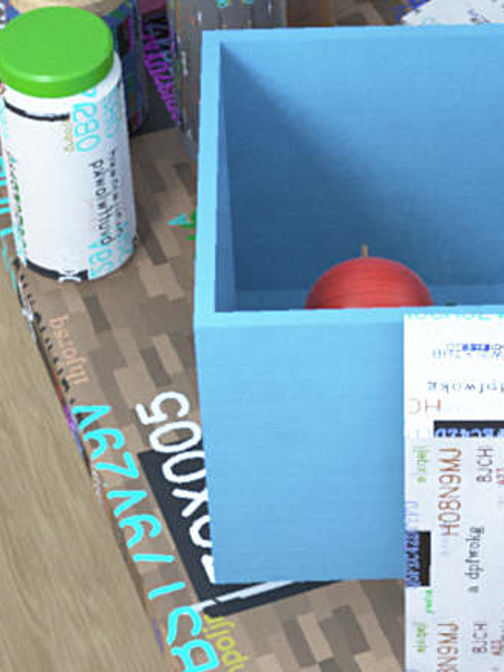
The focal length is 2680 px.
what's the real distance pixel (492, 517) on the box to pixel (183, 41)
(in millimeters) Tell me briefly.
About 415 mm, straight-line.
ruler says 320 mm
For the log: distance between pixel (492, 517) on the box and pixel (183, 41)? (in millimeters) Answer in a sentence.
I get 320 mm.
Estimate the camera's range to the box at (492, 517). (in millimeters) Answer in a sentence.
The camera is 845 mm from the box at (492, 517).
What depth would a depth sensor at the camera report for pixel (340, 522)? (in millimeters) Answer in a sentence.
The depth is 949 mm.
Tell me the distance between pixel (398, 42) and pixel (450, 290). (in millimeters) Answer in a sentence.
I get 128 mm.
